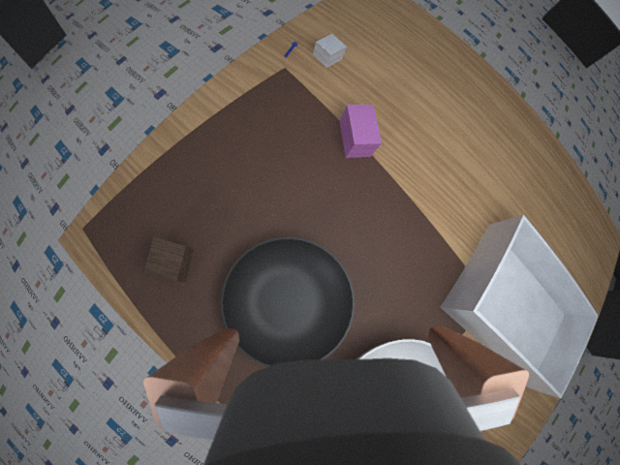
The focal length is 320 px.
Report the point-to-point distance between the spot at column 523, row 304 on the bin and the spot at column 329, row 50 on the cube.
56.6 cm.

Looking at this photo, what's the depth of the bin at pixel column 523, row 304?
48.7 cm.

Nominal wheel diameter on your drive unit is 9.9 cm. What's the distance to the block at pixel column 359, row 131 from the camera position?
43.4 cm.

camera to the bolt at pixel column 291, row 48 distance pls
49.3 cm.

